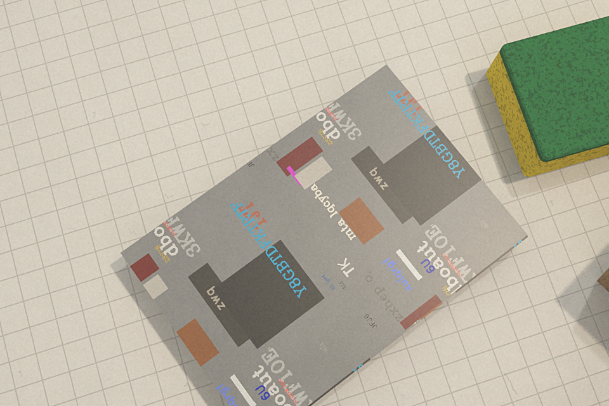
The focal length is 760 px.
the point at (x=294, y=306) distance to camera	39.7 cm
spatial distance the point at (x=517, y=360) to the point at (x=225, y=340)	15.9 cm
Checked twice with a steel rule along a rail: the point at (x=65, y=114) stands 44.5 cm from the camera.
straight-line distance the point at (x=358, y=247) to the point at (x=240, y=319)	7.2 cm
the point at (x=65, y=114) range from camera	44.5 cm
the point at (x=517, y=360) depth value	41.6 cm
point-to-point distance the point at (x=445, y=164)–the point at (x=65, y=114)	22.1 cm
